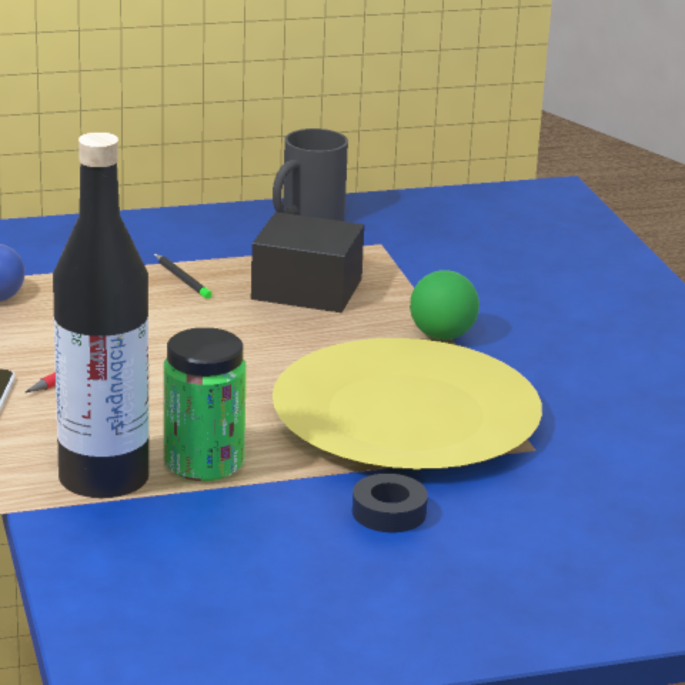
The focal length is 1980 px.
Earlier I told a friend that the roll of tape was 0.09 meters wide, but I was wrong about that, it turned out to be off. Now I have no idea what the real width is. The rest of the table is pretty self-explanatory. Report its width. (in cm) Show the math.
Distance ~ 160.3 cm
Edges: (353, 503), (425, 503)
Size in the image = 425 - 353 = 72 px
True size = distance * size in the image / focal length = 160.3 * 72 / 1980 = 5.8 cm
